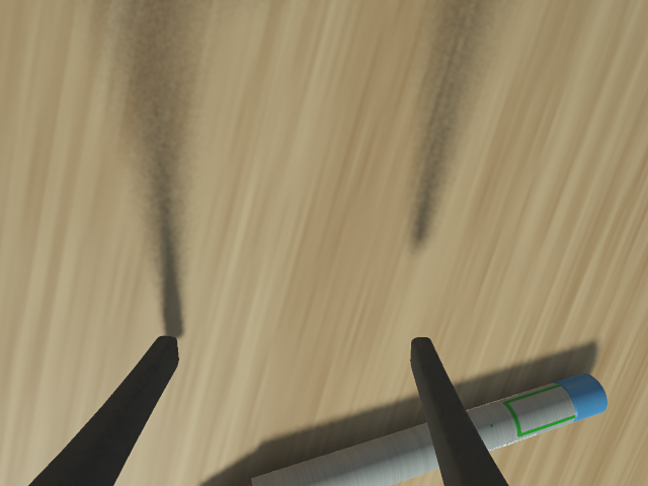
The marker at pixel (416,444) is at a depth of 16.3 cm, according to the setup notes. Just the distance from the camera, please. That's given as 16.3 cm.
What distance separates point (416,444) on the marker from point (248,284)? Straight line: 7.8 cm.
